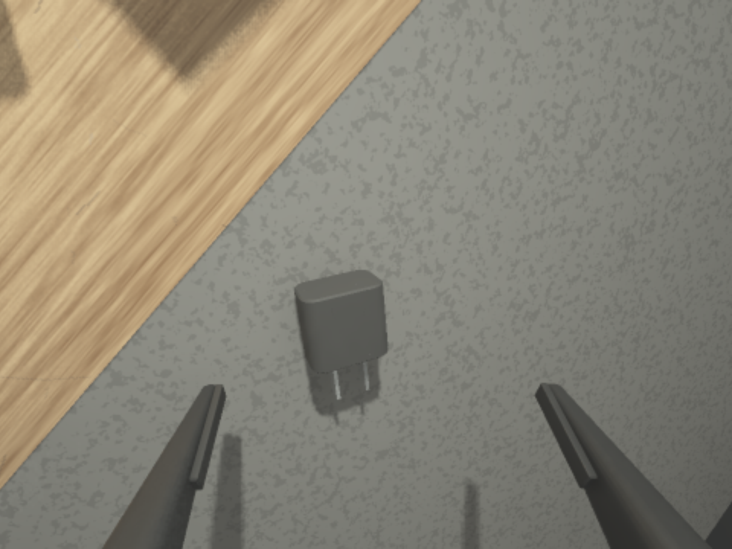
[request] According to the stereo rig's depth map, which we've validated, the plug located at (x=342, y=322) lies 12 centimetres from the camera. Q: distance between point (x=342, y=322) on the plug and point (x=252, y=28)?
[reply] 8.8 centimetres
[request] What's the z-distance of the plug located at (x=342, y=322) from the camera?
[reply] 12 centimetres
